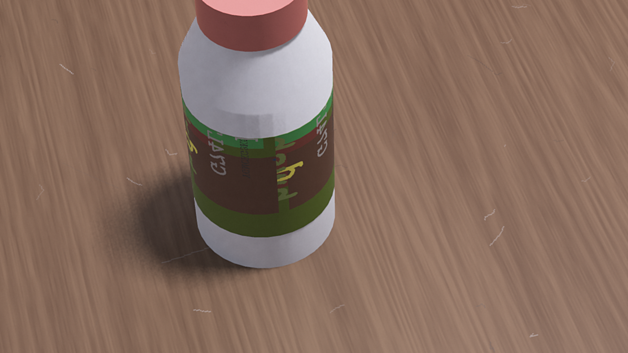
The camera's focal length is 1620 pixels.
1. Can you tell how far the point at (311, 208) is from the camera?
47.2 cm.
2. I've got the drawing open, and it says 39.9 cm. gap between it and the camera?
39.9 cm.
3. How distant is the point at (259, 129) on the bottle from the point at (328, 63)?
2.3 cm.
